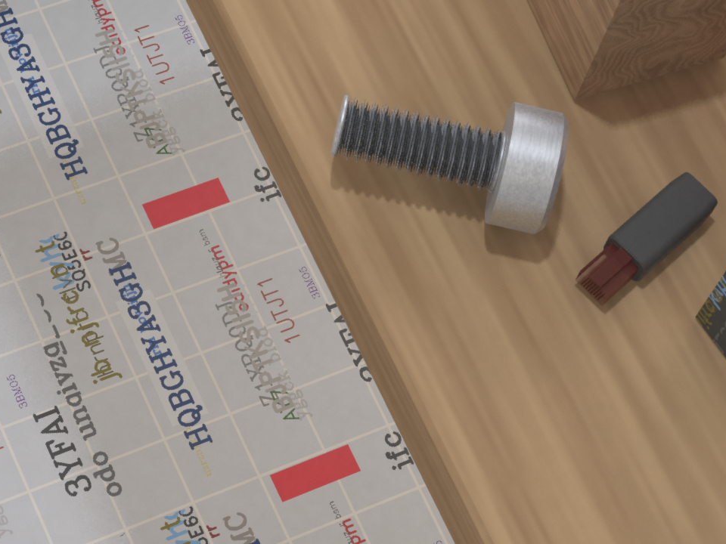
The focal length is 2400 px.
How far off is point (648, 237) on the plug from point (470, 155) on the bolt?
6.2 cm
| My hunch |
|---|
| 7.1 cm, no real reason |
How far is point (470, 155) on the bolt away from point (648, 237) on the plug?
6.2 cm
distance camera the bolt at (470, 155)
72.4 cm
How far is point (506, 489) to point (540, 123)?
11 cm
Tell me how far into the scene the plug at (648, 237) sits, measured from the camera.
73.6 cm
